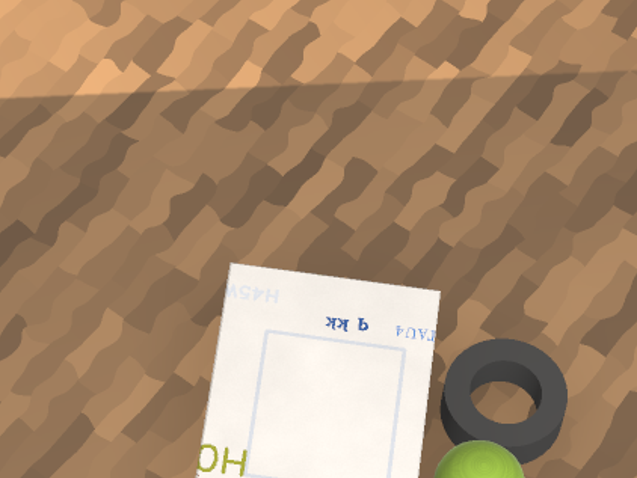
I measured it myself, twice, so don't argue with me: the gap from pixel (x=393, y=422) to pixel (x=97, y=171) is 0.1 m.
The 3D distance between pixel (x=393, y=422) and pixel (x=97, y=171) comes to 0.1 m.
